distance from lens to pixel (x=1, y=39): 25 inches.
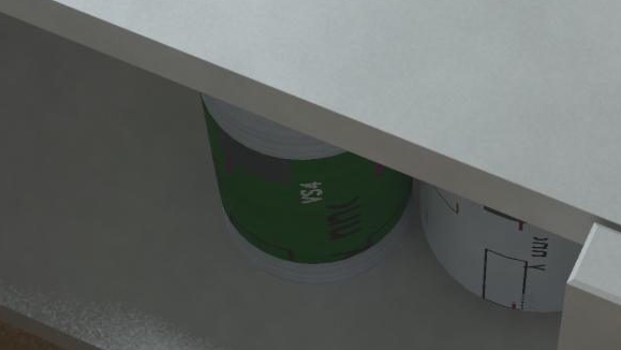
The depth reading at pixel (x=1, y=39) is 25 inches.
